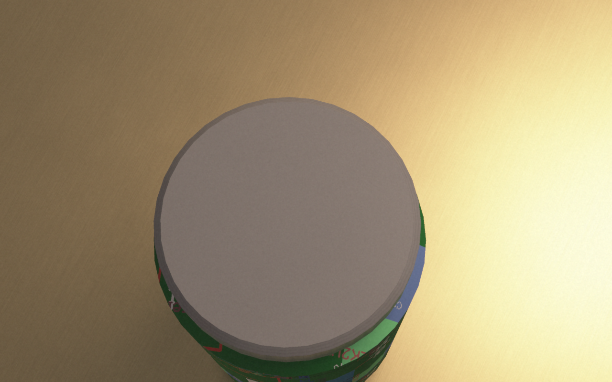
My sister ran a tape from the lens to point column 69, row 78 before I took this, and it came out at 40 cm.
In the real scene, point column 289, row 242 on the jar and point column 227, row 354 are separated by 3.4 cm, point to point.
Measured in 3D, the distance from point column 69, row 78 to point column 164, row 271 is 17.5 cm.
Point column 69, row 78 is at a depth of 40 cm.
